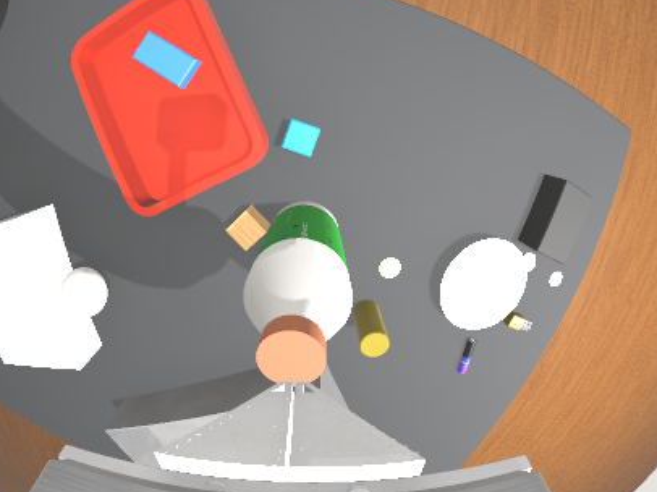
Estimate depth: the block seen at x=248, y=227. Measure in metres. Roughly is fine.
0.28
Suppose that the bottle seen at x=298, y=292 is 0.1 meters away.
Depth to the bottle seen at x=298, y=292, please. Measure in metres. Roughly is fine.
0.1
